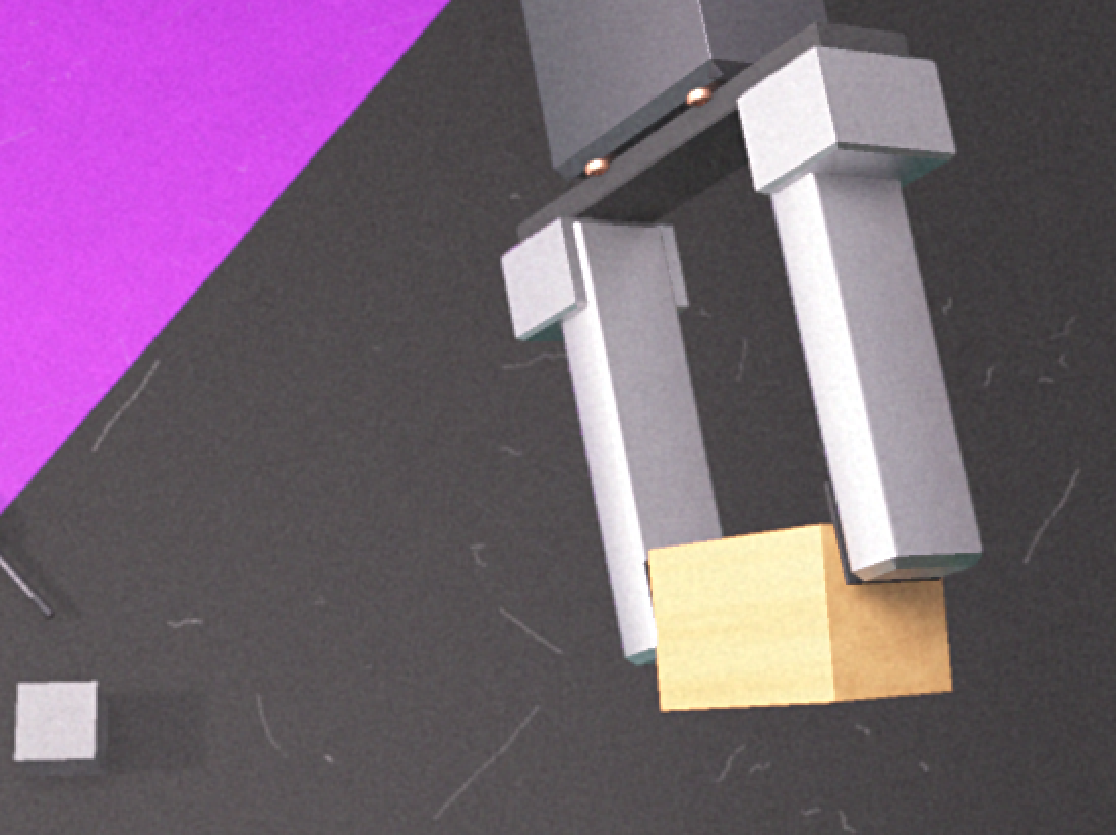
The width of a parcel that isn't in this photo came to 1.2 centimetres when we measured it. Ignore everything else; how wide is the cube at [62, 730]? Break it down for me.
Distance from the camera ≈ 77.5 cm
Opposite edges: (17, 729), (106, 729)
Size in the image = 106 - 17 = 89 px
Focal length ≈ 2230 px
Real size = distance from the camera · size in the image / focal length = 77.5 · 89 / 2230 = 3.1 cm
